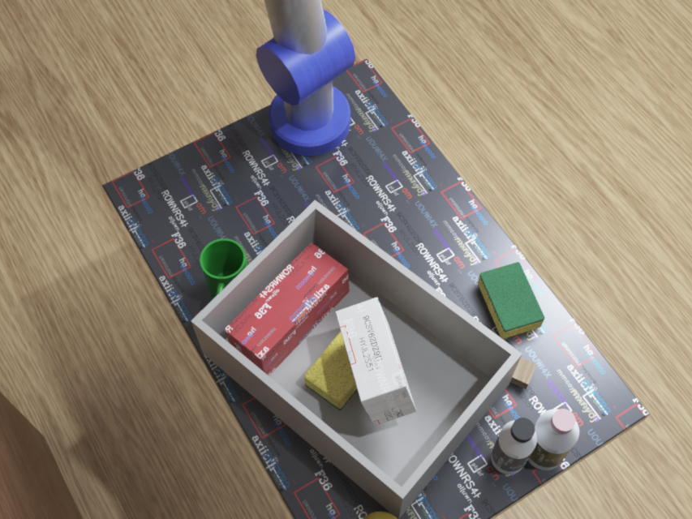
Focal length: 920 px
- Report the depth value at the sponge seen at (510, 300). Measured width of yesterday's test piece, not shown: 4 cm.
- Around 140 cm.
